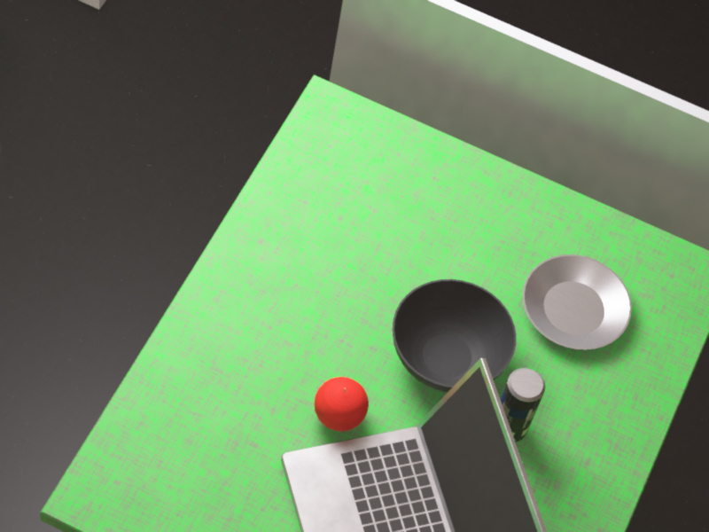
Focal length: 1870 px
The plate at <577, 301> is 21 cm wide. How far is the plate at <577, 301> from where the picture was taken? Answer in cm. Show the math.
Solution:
True size ~ 21.0 cm (as stated)
Endpoints: (523, 301), (630, 301)
Size in the image = 630 - 523 = 107 px
Depth = focal length * true size / size in the image = 1870 * 21.0 / 107 = 367.0 cm
